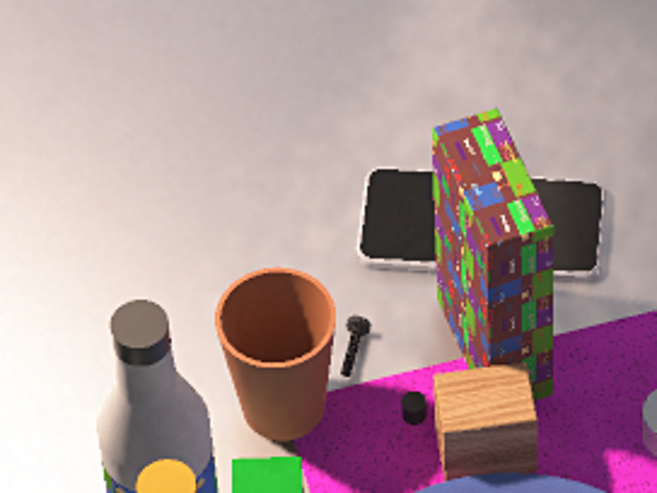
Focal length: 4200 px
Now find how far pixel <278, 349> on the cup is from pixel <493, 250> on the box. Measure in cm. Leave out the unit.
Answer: 19
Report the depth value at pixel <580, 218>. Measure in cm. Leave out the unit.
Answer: 245
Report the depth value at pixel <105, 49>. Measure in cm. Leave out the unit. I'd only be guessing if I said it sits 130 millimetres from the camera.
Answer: 255
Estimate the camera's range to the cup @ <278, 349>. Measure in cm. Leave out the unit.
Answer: 239
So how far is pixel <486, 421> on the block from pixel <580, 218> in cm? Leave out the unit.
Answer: 19
